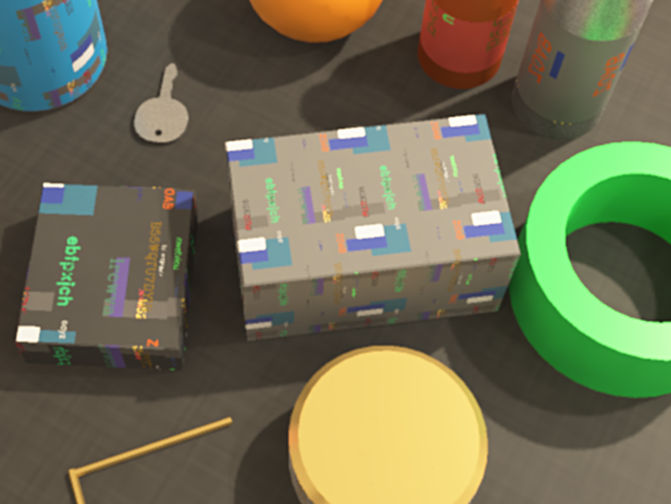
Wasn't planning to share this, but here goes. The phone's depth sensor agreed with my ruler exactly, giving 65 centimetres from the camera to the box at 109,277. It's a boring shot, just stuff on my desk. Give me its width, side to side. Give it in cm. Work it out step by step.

Depth ~ 65.0 cm (given)
Opposite edges: (29, 268), (191, 284)
Size in the image = sqrt((191 - 29)**2 + (284 - 268)**2) = 163 px
Focal length ~ 1120 px
Actual size = depth * size in the image / focal length = 65.0 * 163 / 1120 = 9.5 cm
